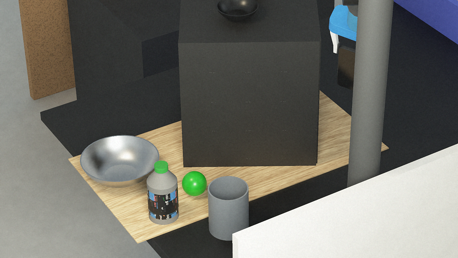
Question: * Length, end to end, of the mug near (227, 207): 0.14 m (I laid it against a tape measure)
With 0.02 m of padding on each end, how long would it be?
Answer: 0.18 m

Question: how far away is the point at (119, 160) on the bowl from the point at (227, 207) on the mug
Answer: 0.39 m

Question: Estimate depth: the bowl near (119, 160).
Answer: 3.02 m

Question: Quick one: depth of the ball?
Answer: 2.88 m

